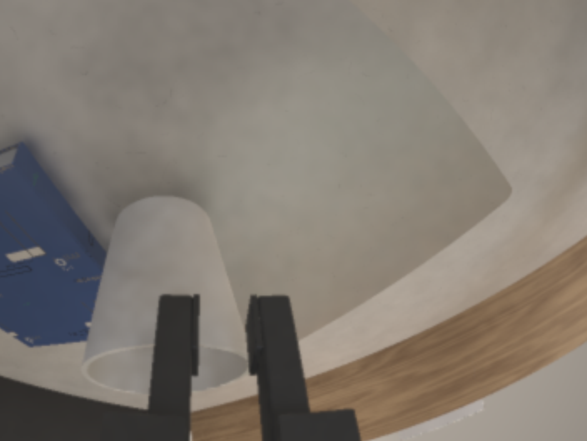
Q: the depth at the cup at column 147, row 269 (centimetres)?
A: 17.3 cm
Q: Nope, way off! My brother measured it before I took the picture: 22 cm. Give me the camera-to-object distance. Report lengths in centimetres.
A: 22 cm
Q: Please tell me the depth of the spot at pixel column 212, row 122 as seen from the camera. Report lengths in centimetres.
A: 23.5 cm
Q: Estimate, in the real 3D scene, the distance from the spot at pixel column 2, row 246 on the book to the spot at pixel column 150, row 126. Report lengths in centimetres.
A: 16.3 cm
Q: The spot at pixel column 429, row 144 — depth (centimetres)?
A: 30.2 cm
